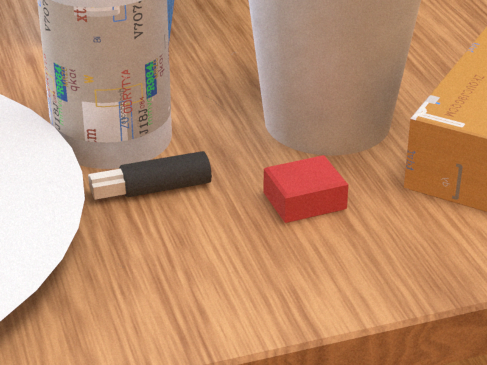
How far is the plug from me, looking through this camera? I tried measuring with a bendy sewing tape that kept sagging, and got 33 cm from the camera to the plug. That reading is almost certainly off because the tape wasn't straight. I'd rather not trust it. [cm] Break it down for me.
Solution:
Real size ≈ 5.7 cm
Endpoints: (90, 187), (210, 166)
Size in the image = √((210 − 90)² + (187 − 166)²) = 122 px
Focal length ≈ 1160 px
Depth = focal length × real size ÷ size in the image = 1160 × 5.7 ÷ 122 = 54.2 cm
